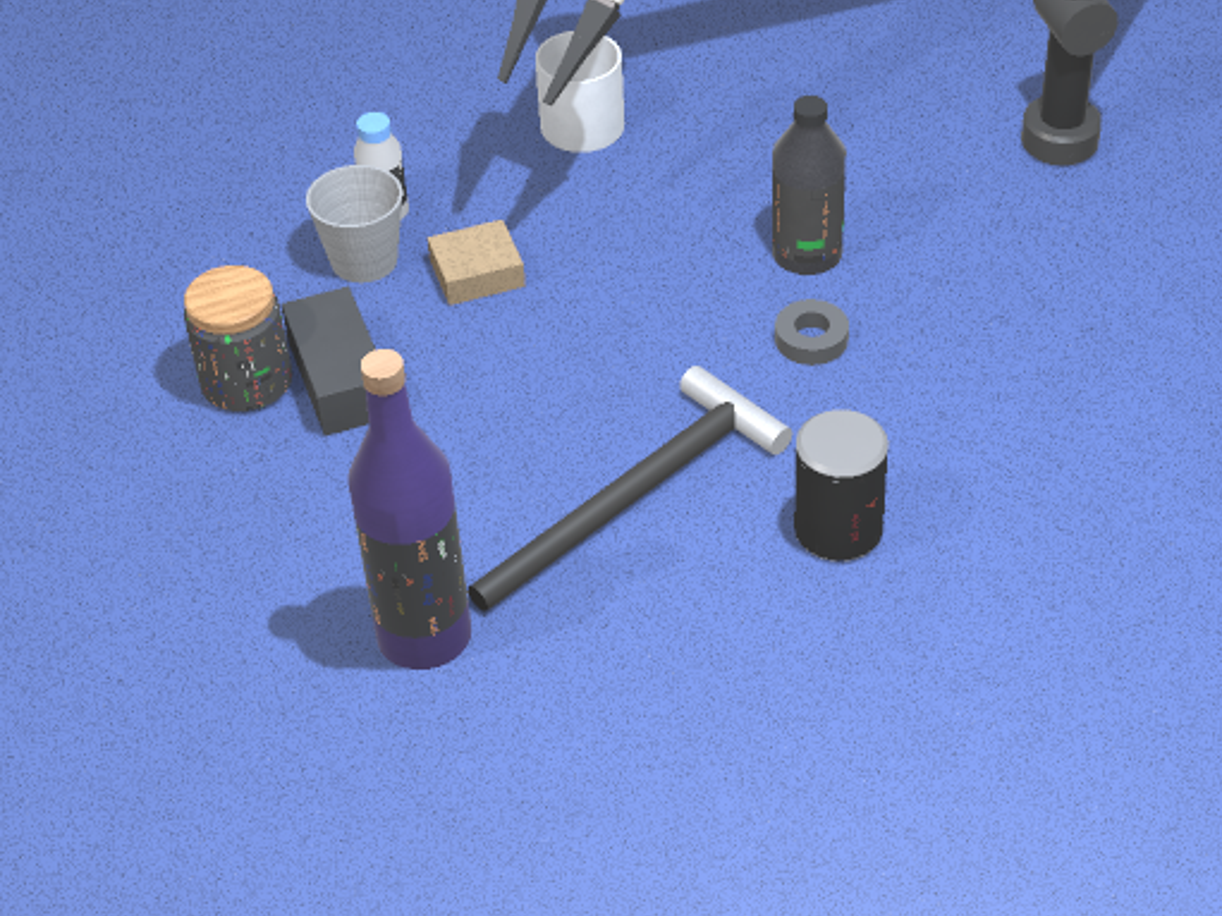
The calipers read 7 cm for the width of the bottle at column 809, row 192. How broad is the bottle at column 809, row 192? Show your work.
Actual span = 7.0 cm (as stated)
So the width is 7.0 cm.
